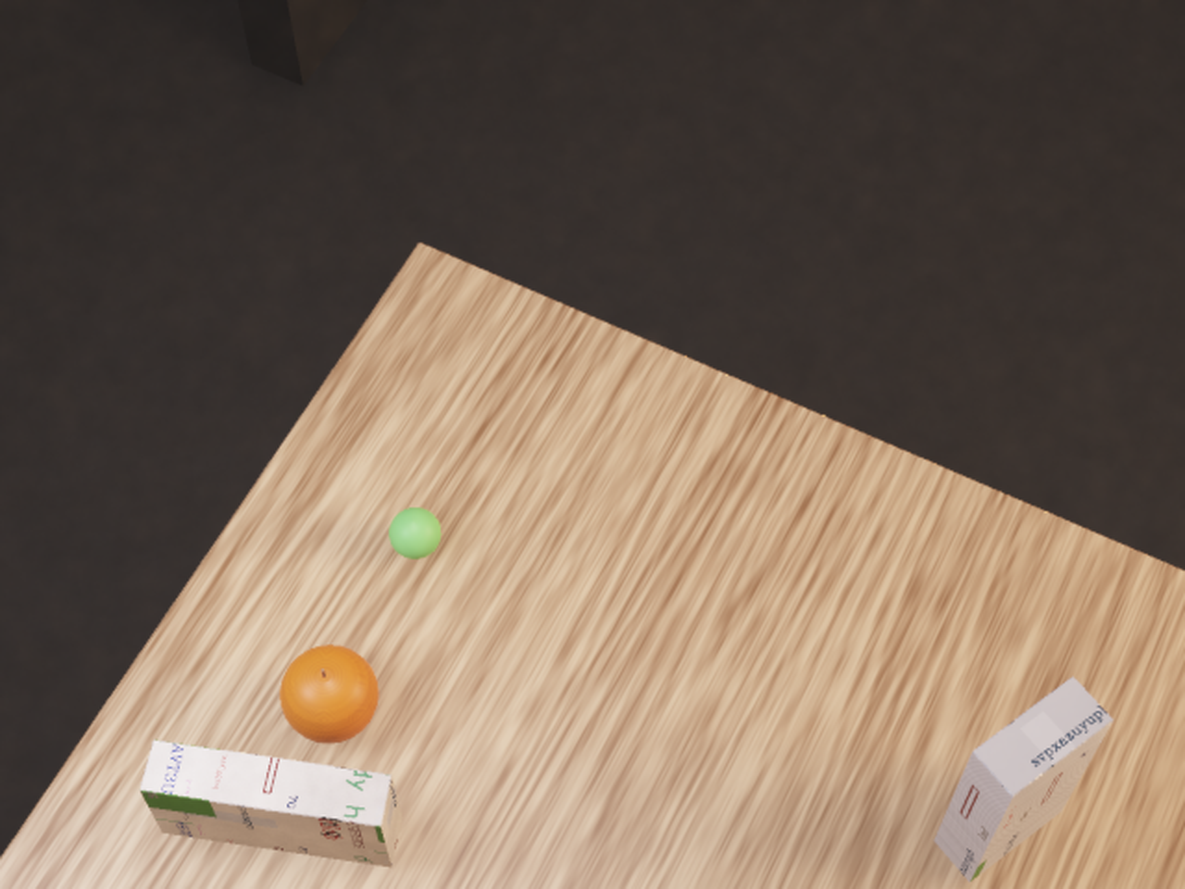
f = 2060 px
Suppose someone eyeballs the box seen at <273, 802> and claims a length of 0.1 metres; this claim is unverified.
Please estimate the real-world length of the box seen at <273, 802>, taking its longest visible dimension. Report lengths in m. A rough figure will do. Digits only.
0.2

